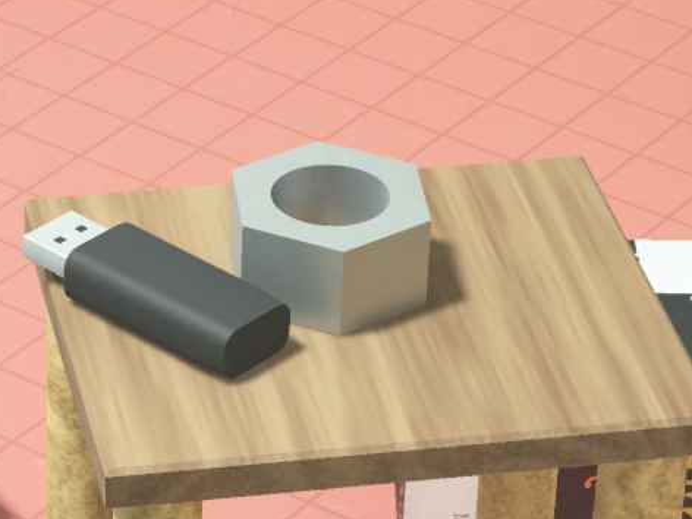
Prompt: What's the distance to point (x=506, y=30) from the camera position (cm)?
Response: Roughly 116.1 centimeters.

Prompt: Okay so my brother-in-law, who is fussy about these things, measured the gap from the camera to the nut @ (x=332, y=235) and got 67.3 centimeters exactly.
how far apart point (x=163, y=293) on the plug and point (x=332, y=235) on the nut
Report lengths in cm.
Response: Roughly 3 centimeters.

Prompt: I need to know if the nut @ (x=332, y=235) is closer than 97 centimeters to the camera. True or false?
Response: True.

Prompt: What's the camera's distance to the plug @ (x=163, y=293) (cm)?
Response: Roughly 66.8 centimeters.

